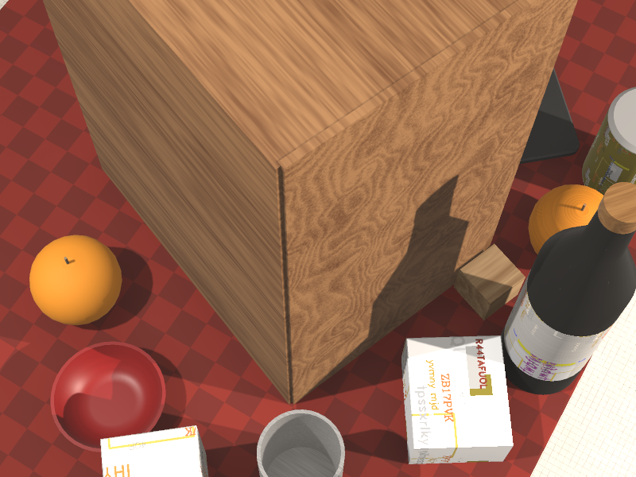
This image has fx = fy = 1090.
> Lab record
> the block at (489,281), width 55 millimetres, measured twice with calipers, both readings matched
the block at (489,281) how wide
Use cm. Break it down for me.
Real size = 5.5 cm, as given
Answer: 5.5 cm
